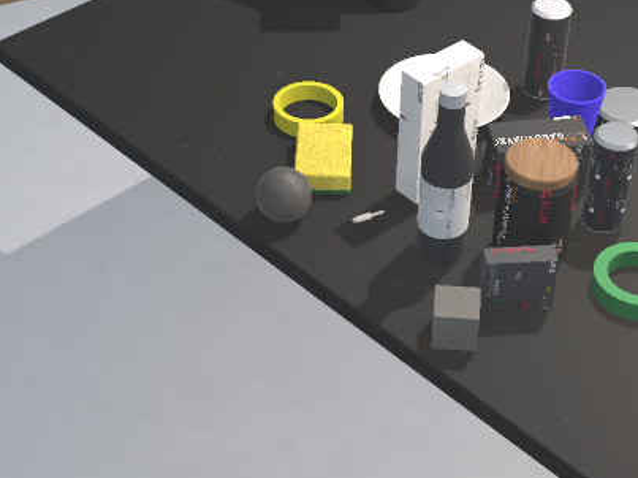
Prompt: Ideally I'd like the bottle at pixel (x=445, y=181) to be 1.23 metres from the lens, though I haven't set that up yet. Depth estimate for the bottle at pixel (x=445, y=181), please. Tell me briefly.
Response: Approximately 1.55 metres.

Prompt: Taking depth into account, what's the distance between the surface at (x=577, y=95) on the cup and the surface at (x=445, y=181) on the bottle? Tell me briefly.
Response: Roughly 0.34 metres.

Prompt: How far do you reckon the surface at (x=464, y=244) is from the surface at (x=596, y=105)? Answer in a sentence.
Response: I get 0.27 metres.

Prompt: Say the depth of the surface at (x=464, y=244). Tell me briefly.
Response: Close to 1.63 metres.

